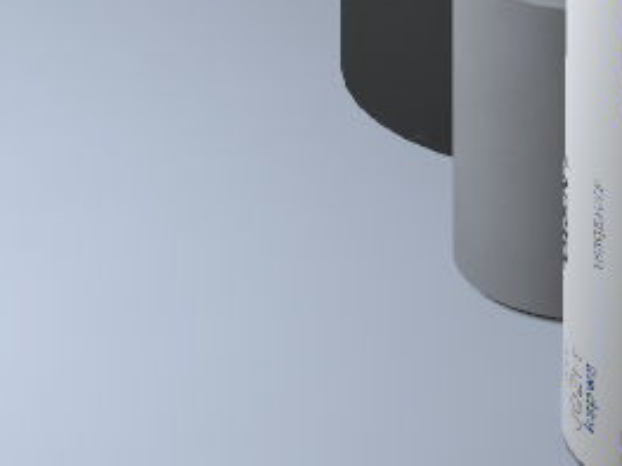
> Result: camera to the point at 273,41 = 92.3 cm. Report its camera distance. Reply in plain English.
The distance between the lens and the point at 273,41 is 92.3 cm.
